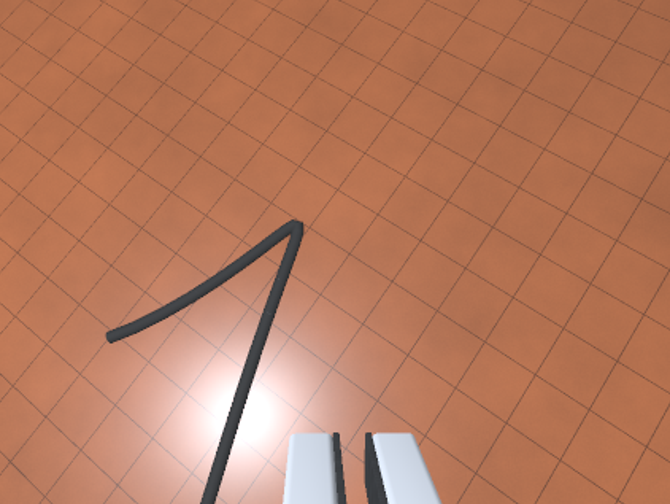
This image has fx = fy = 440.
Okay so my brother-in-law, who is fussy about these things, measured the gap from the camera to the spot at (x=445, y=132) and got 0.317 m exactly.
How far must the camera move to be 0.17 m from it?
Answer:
0.147 m.
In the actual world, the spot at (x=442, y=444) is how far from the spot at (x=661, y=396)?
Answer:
0.128 m.
